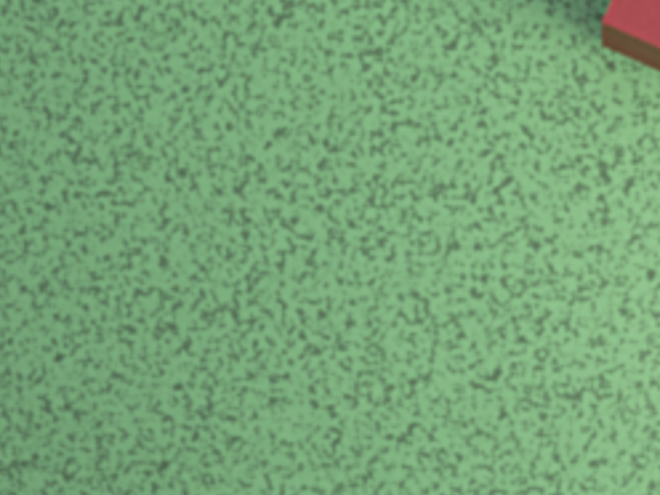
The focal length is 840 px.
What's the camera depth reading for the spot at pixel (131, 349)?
37.5 centimetres

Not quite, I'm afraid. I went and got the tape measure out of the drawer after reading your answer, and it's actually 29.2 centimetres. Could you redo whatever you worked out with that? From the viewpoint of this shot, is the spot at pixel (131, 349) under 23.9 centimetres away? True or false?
False

